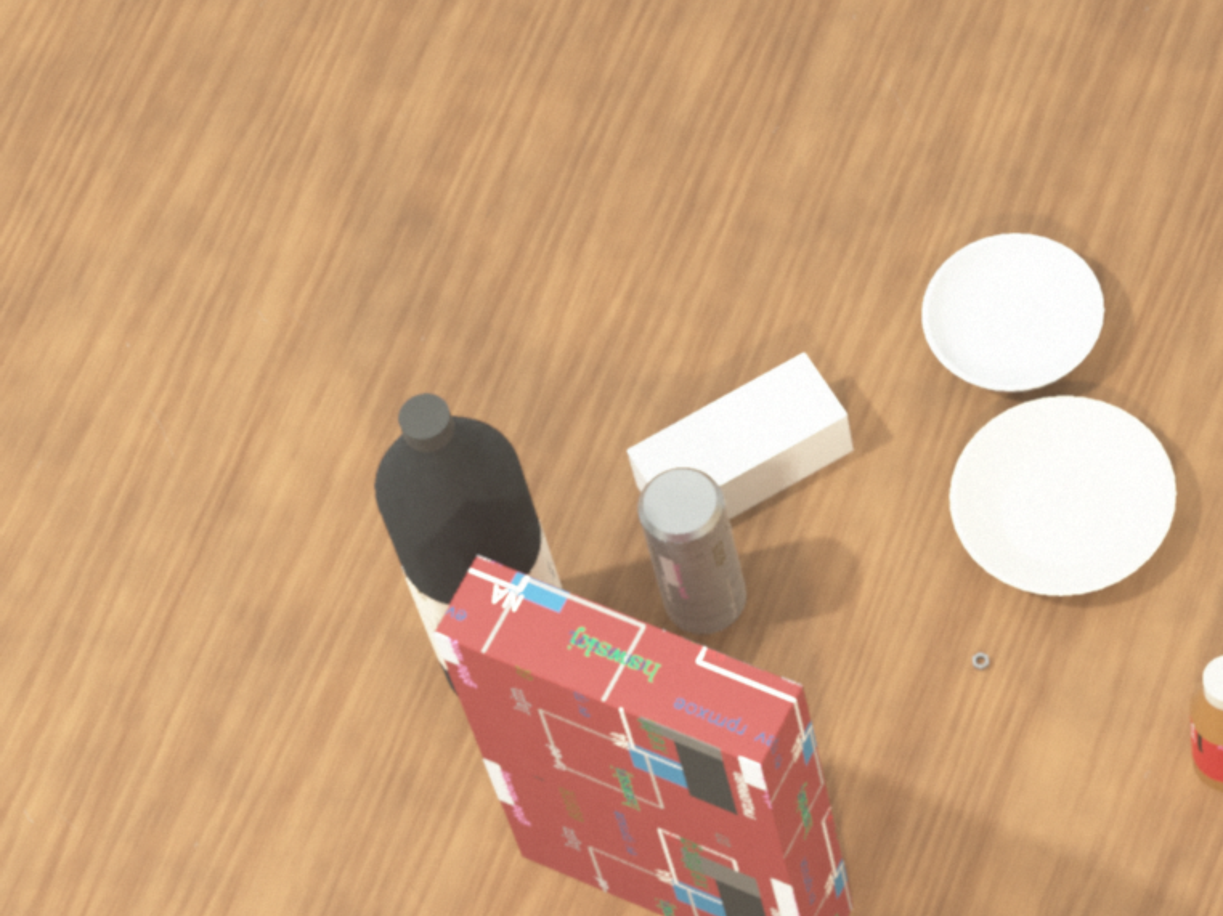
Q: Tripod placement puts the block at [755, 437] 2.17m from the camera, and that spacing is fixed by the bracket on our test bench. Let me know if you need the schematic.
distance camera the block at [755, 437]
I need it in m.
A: 2.17
